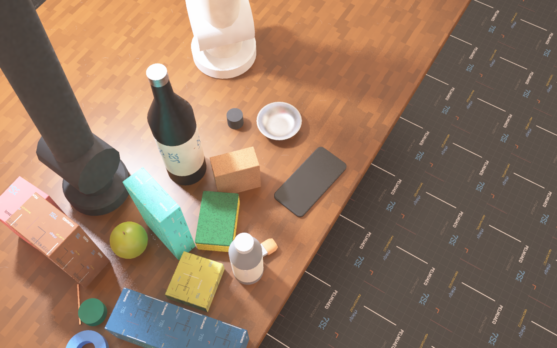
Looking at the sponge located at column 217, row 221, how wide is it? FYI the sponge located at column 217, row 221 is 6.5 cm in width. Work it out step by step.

Actual span = 6.5 cm (given)
So the width is 6.5 cm.
